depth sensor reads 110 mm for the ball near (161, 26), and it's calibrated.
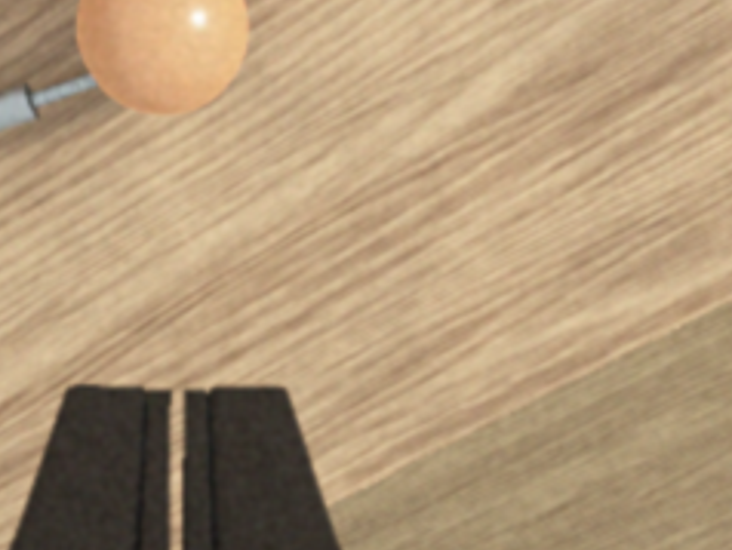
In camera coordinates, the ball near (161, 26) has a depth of 110 mm.
